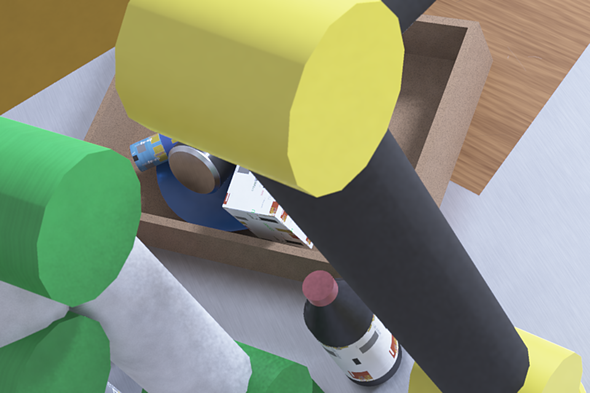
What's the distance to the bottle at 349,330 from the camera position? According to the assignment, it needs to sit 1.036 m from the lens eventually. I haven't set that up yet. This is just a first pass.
The bottle at 349,330 is at a depth of 1.271 m.
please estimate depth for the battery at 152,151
The range from the camera to the battery at 152,151 is 1.538 m.
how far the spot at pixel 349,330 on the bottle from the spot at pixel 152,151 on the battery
A string stretched from the spot at pixel 349,330 on the bottle to the spot at pixel 152,151 on the battery would measure 0.381 m.
